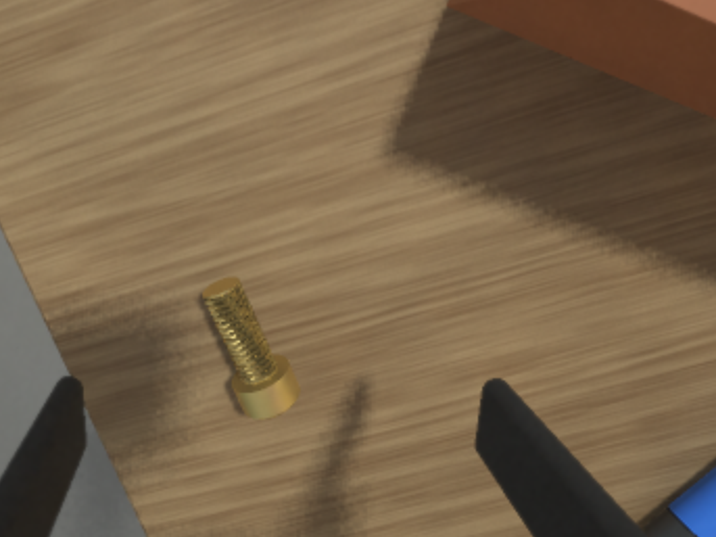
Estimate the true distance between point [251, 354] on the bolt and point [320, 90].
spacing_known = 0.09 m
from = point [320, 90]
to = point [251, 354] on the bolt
0.09 m
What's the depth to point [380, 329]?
That's 0.218 m.
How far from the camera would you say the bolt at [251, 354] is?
The depth is 0.194 m.
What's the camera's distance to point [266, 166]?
That's 0.188 m.
